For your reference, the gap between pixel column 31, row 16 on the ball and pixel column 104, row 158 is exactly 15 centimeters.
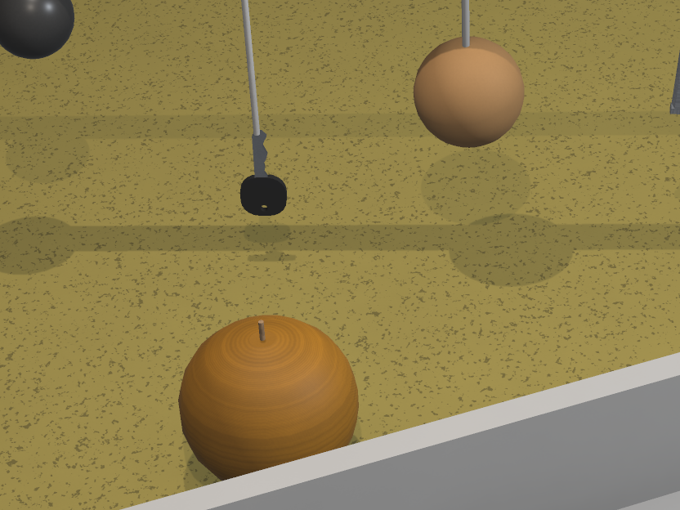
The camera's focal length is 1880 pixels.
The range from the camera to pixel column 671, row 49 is 86.4 centimeters.
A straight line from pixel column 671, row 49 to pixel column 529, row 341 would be 22.2 centimeters long.
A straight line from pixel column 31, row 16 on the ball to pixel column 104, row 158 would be 15 centimeters long.
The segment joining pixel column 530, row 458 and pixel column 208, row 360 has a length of 11 centimeters.
